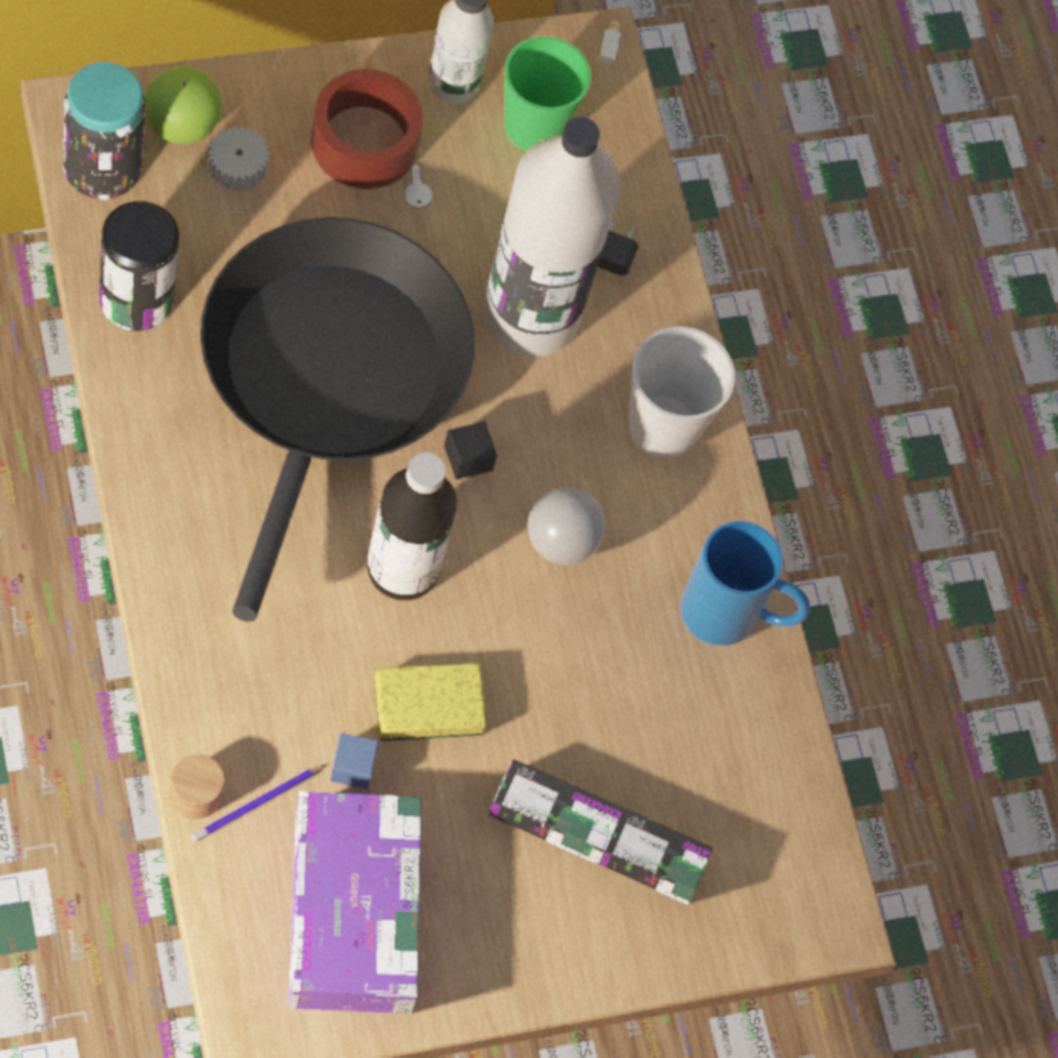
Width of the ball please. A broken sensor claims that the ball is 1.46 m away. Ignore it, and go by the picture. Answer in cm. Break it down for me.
Distance ≈ 294.1 cm
Edge pixels: (529, 525), (605, 525)
Size in pixels = 605 - 529 = 76 px
Focal length ≈ 3450 px
True size = distance × size in pixels / focal length = 294.1 × 76 / 3450 = 6.5 cm
